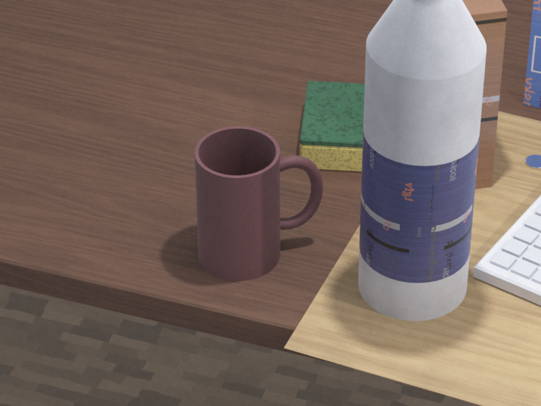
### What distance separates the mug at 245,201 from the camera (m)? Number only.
1.4

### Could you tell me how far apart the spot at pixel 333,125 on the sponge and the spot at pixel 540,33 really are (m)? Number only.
0.2

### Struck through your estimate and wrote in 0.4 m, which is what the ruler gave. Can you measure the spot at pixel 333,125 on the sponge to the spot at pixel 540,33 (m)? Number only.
0.4

